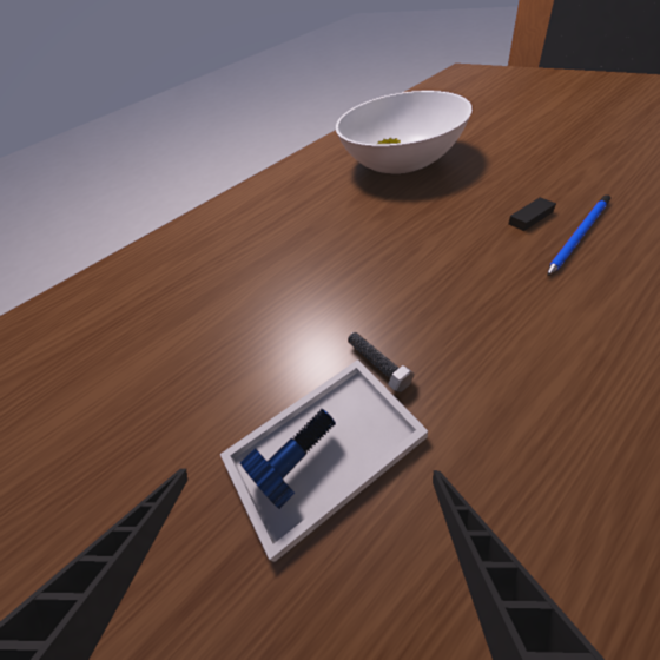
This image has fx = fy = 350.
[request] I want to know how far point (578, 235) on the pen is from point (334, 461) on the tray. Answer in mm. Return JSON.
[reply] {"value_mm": 315}
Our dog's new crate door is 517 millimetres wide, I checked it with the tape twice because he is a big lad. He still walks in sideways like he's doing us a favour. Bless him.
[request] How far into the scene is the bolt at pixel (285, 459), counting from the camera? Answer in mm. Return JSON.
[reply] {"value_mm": 221}
